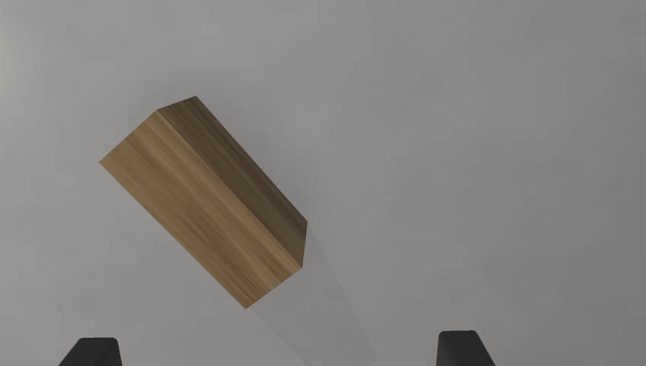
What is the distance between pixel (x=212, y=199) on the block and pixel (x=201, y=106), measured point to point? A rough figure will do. about 7 centimeters
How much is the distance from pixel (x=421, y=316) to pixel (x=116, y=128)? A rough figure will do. about 24 centimeters
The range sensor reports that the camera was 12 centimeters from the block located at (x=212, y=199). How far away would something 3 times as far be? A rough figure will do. 36 centimeters
